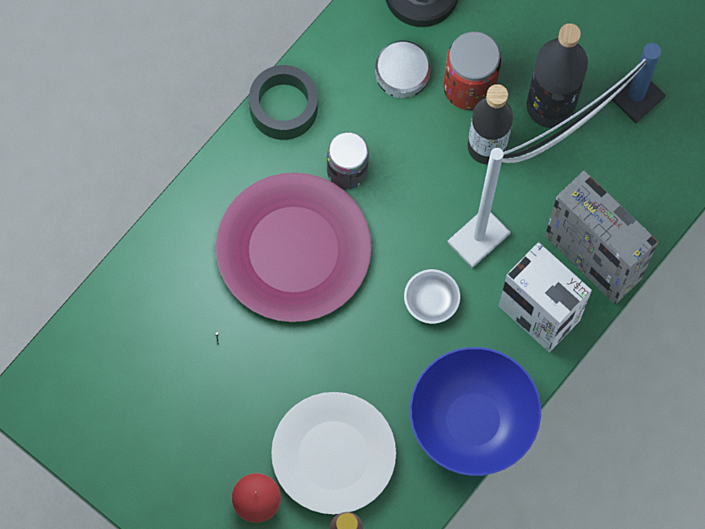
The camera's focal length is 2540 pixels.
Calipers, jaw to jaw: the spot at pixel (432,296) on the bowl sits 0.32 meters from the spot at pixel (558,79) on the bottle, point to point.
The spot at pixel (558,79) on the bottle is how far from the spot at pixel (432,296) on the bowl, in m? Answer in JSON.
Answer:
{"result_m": 0.32}
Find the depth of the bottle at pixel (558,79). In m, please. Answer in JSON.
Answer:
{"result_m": 3.11}
